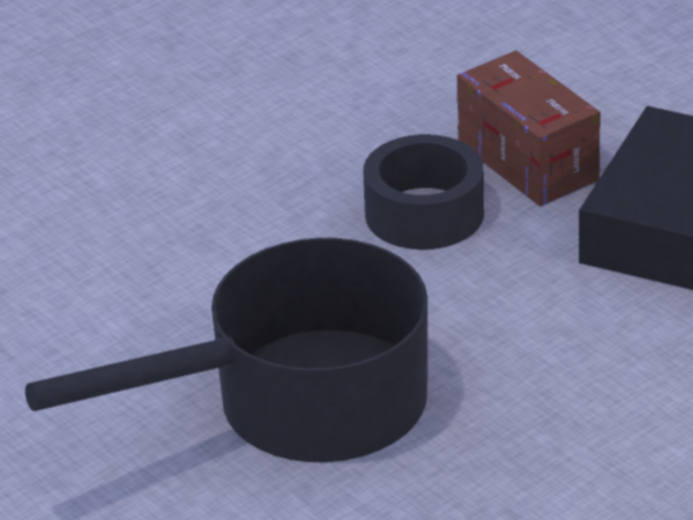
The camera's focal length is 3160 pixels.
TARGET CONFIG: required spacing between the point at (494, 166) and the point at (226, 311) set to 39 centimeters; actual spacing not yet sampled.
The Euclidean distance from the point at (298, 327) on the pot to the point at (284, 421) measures 16 centimeters.
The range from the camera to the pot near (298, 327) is 260 centimeters.
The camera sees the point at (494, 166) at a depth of 277 centimeters.
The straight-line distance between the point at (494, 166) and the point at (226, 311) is 36 centimeters.
